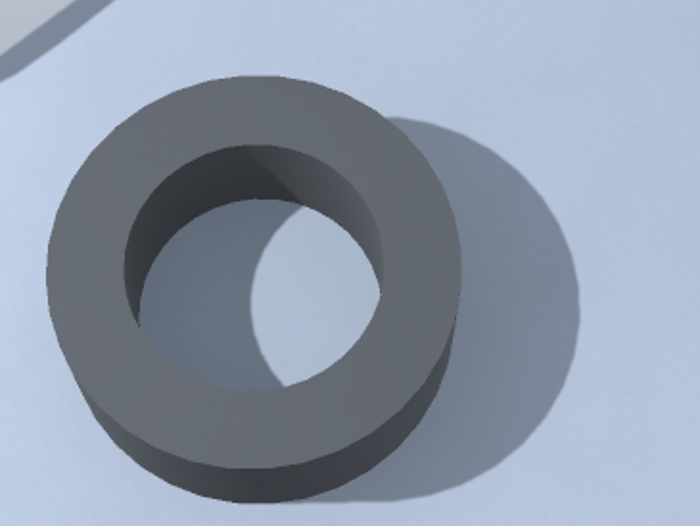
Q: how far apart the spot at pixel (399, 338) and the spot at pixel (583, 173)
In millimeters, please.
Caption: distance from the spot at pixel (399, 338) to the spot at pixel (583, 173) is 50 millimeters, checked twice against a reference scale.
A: 50
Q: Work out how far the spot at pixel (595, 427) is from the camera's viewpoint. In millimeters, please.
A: 299
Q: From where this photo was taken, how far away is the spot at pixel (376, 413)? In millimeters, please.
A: 277
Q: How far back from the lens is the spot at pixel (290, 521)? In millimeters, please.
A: 294
